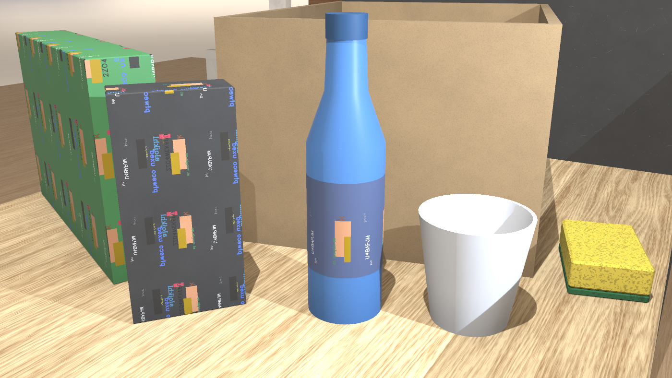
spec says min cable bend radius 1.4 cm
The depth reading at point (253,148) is 59.1 cm.
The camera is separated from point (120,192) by 44.3 cm.
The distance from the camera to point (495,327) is 46.2 cm.
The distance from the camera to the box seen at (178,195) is 45.9 cm.
